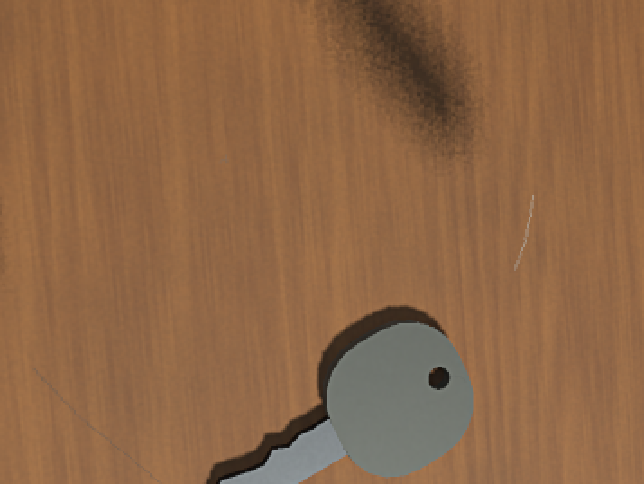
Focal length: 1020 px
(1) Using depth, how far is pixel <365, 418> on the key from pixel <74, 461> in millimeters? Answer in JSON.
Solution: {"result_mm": 47}
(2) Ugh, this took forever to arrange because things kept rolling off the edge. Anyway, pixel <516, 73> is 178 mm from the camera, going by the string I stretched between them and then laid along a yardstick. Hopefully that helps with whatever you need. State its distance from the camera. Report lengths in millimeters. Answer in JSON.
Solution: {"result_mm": 178}
